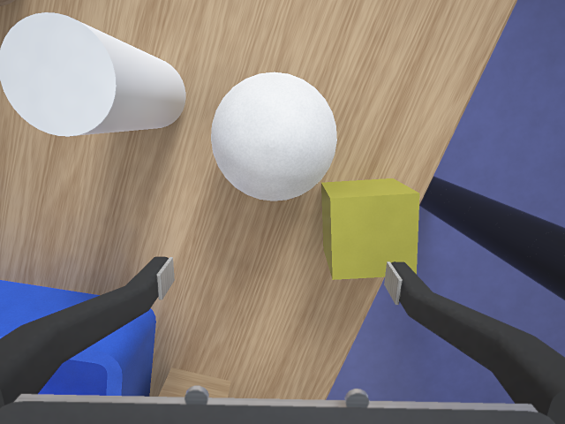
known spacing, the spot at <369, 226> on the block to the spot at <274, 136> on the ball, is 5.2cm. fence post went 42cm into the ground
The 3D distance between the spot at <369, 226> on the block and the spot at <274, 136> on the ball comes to 5.2cm.
